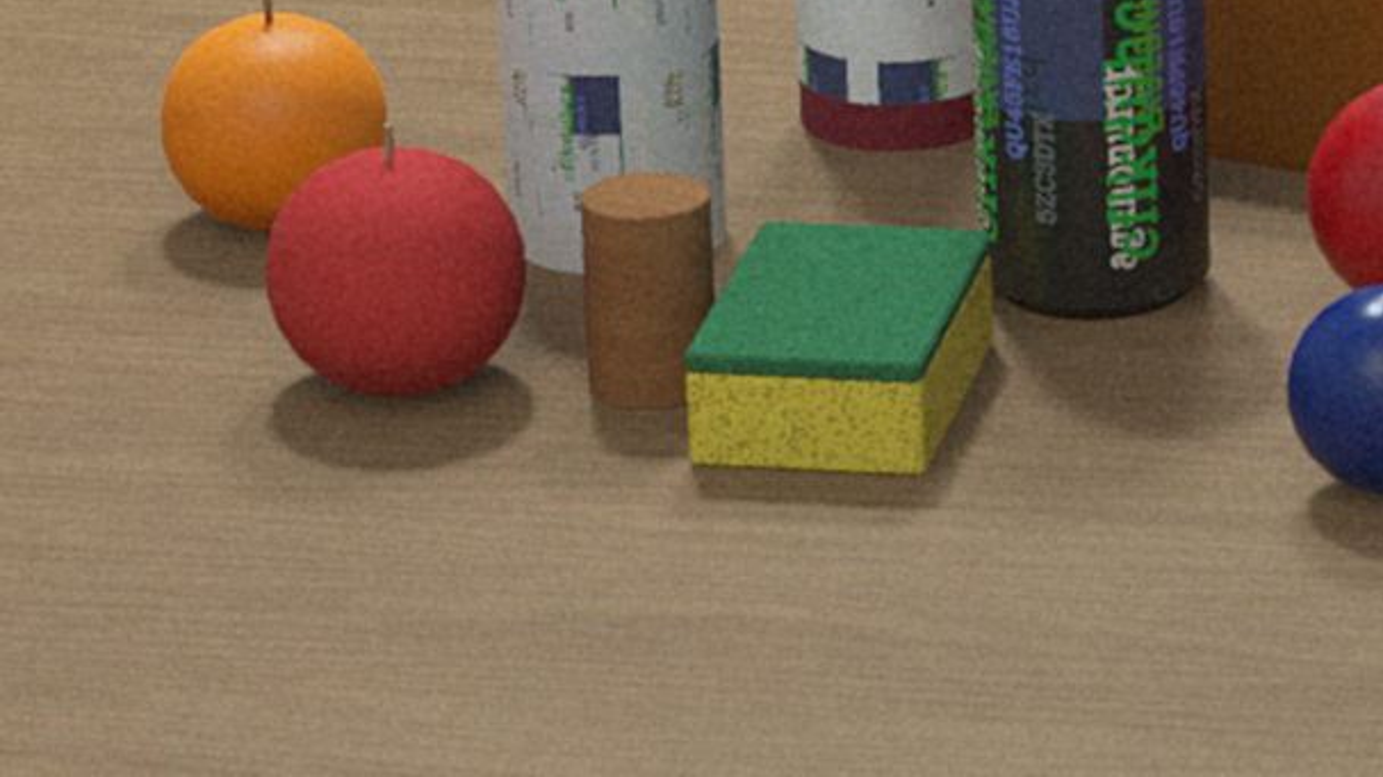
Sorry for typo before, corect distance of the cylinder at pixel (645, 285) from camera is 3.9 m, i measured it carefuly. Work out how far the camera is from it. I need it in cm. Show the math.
Depth ≈ 390.0 cm (from the question)
No estimate is needed, so the answer is 390.0 cm.
